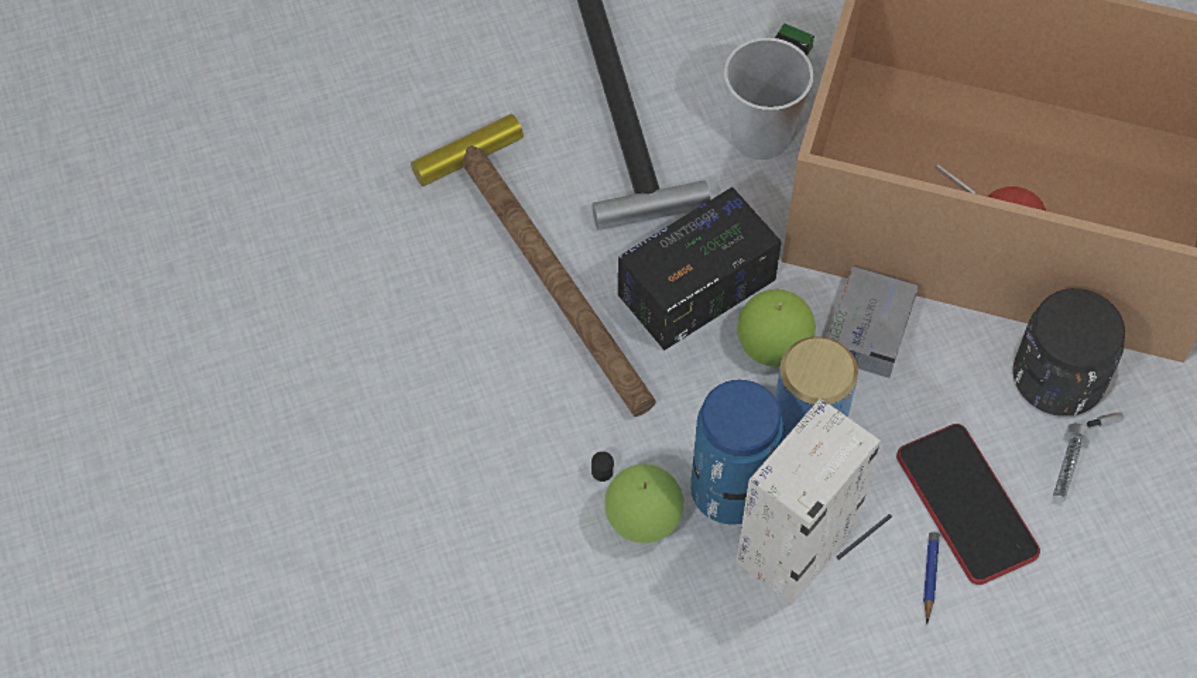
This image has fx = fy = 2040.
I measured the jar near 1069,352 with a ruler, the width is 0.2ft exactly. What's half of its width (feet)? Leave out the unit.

0.1

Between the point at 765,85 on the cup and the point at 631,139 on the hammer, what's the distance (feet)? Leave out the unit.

0.3

